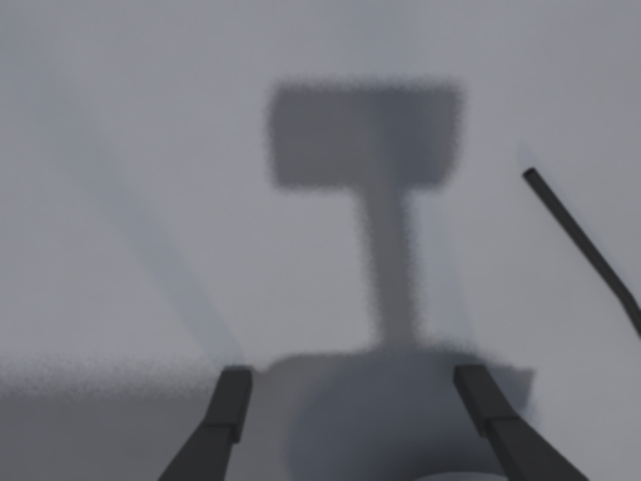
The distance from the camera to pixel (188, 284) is 111 millimeters.
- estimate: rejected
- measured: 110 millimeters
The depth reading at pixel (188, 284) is 110 millimeters.
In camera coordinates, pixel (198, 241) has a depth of 105 millimeters.
